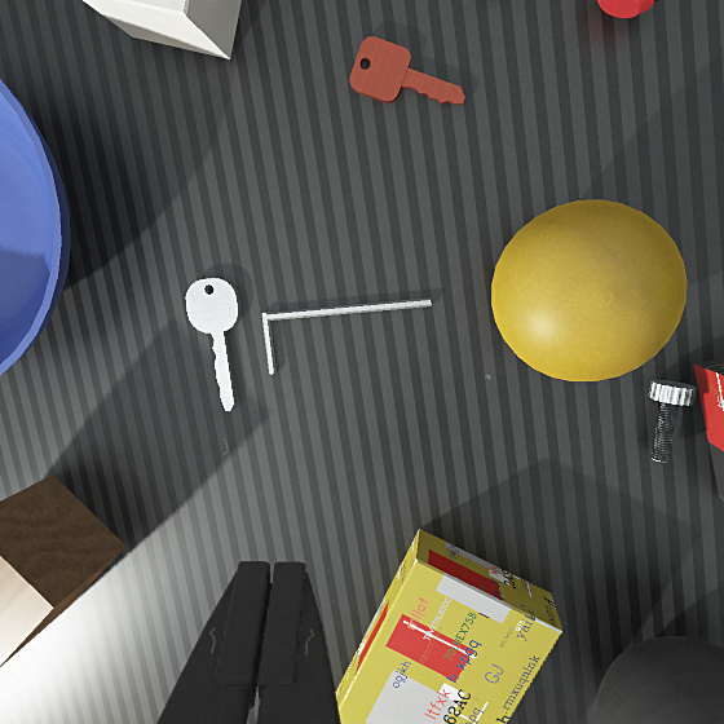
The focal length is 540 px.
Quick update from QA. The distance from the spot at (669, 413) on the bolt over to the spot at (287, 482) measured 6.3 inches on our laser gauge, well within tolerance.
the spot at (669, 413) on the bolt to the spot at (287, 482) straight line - 6.3 inches.
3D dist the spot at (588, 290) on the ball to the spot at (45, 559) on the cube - 9.3 inches.
